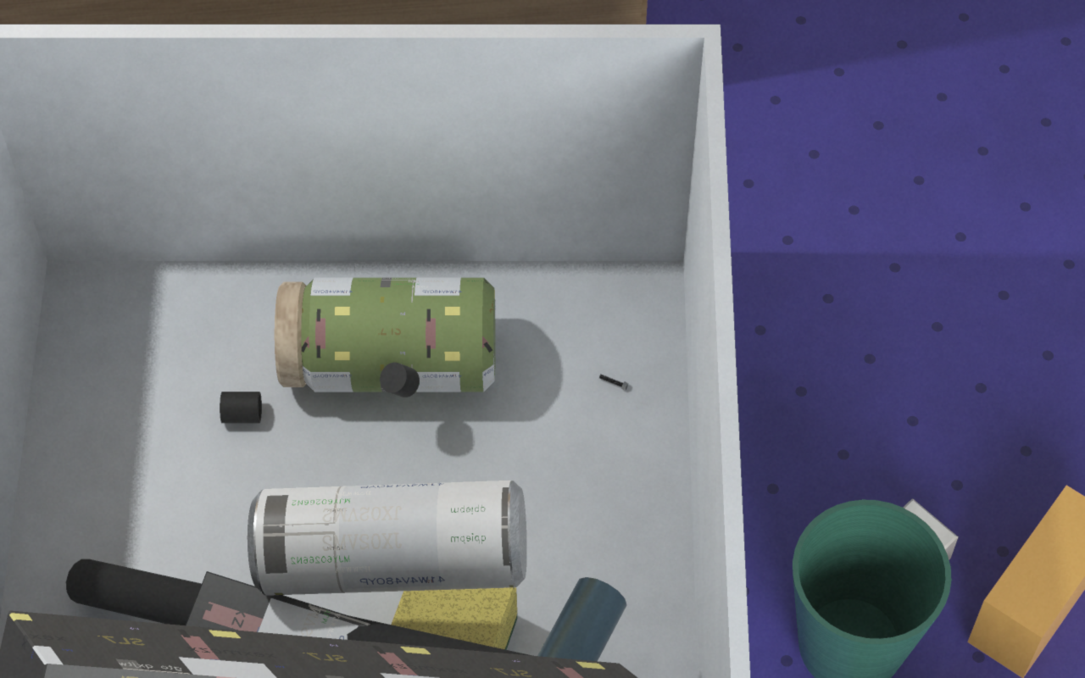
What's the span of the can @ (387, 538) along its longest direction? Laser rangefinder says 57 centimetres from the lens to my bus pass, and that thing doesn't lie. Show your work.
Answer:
Distance from the camera ≈ 112.3 cm
Edges: (247, 542), (526, 533)
Size in the image = √((526 − 247)² + (542 − 533)²) = 279 px
Focal length ≈ 2300 px
True size = distance from the camera × size in the image / focal length = 112.3 × 279 / 2300 = 13.6 cm
